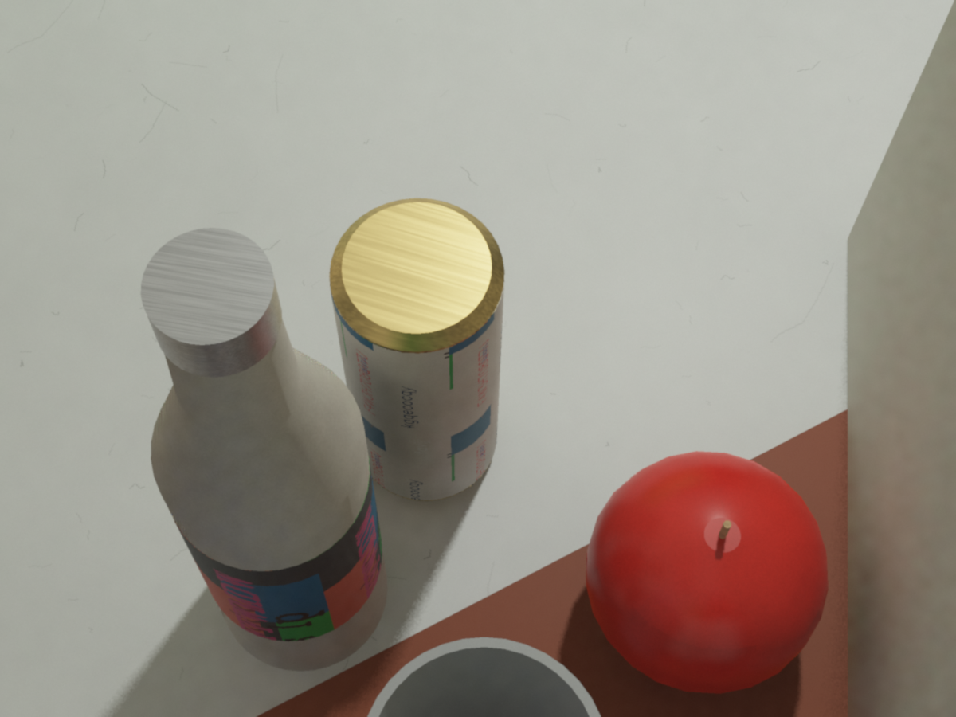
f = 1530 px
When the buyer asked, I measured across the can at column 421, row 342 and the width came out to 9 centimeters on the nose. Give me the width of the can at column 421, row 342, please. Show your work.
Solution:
Physical span ≈ 9.0 cm (given)
No estimate is needed, so the answer is 9.0 cm.
